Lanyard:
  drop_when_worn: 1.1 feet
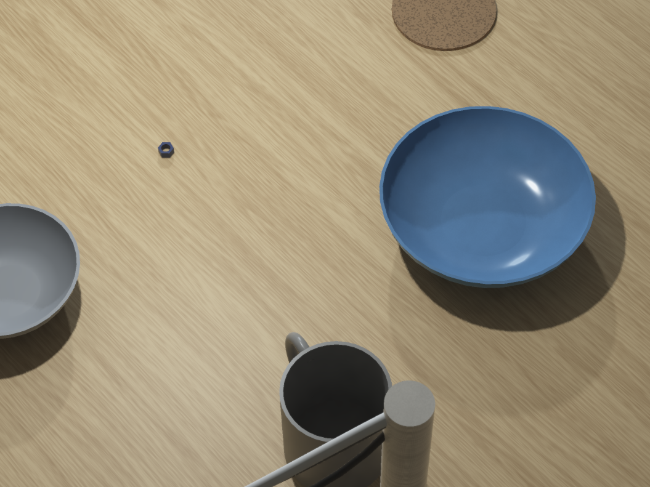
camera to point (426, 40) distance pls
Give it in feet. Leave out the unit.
4.9
